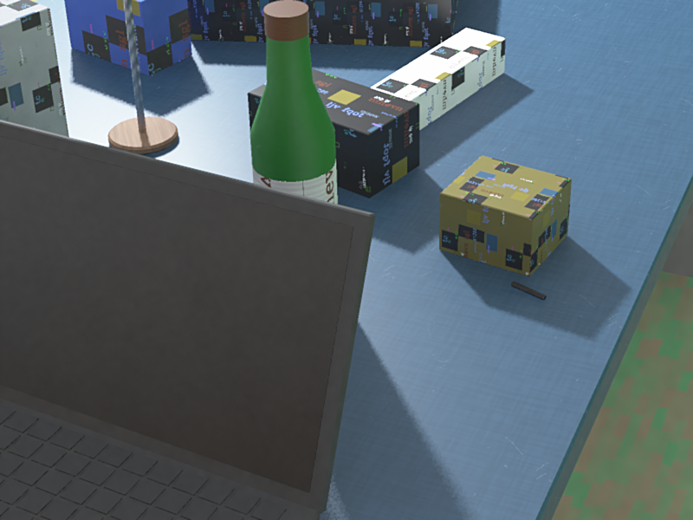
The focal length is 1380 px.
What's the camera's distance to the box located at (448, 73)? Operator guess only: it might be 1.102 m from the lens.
1.285 m
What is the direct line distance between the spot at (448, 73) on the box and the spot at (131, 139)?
0.298 m
